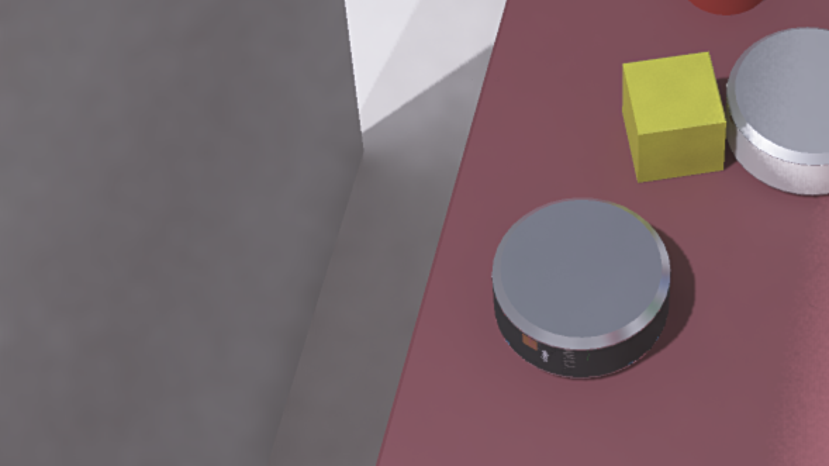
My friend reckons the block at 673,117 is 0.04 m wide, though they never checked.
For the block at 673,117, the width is 0.05 m.
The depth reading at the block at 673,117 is 1.34 m.
